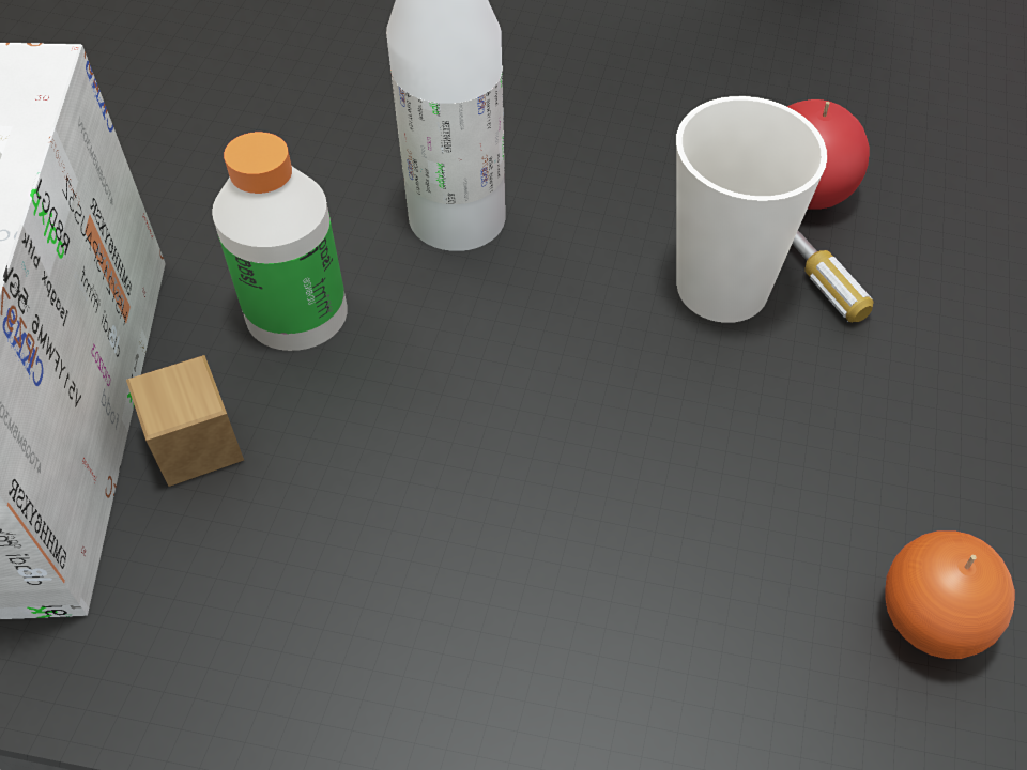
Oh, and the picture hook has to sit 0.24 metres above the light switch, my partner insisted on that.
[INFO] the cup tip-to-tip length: 0.128 metres
